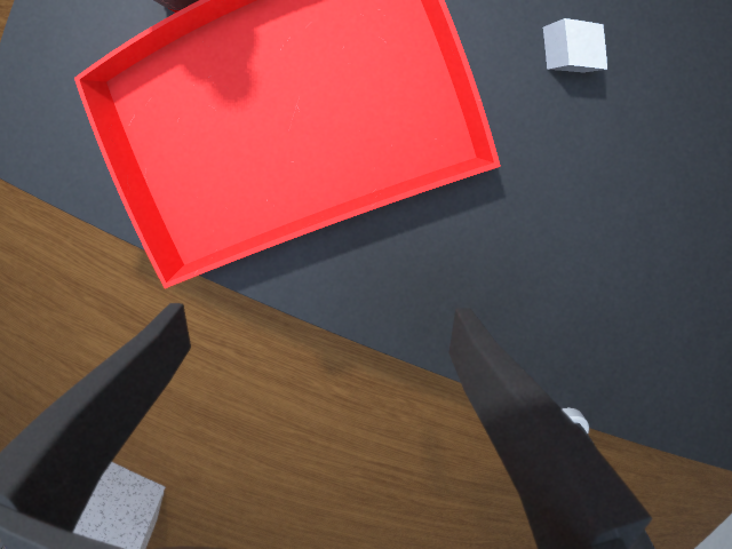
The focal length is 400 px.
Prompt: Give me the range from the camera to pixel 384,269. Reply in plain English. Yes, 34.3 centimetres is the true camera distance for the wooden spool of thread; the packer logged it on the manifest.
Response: Pixel 384,269 sits 37.9 centimetres from the camera.

